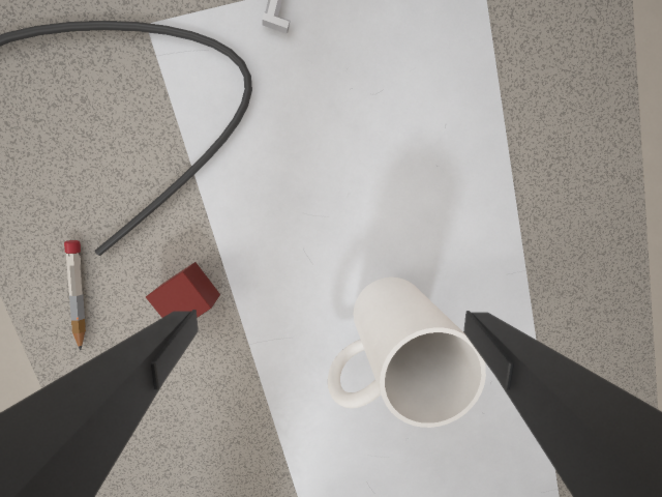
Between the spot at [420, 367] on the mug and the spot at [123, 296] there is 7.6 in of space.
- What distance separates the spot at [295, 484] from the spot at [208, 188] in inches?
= 8.7
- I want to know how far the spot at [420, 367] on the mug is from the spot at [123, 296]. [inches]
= 7.6
